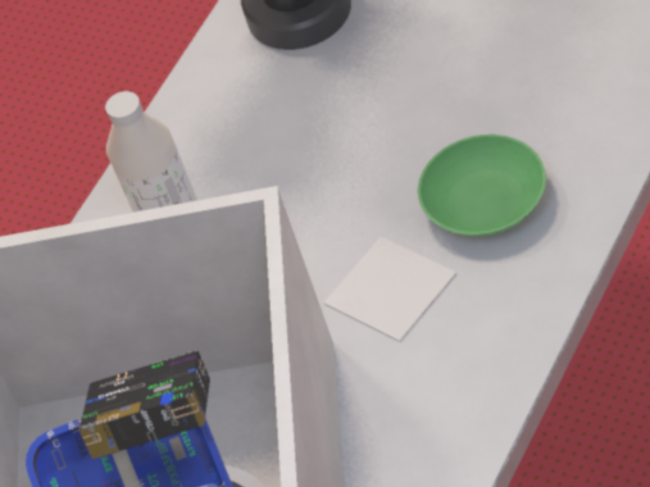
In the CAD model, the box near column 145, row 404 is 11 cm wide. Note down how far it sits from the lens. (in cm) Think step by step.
Real size ≈ 11.0 cm (given)
Opposite edges: (80, 424), (209, 385)
Apparent size = √((209 − 80)² + (424 − 385)²) = 135 px
Focal length ≈ 2310 px
Depth = focal length × real size / apparent size = 2310 × 11.0 / 135 = 188.2 cm
